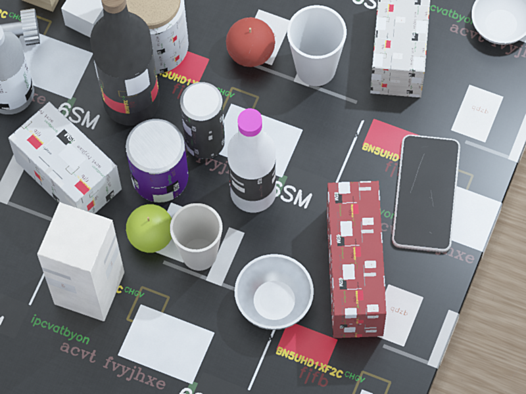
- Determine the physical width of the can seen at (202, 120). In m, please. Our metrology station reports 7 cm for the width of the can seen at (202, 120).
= 0.07
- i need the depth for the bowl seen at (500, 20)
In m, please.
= 3.7
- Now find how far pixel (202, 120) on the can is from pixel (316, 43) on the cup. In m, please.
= 0.32
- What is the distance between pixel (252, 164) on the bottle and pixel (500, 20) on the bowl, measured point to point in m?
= 0.61
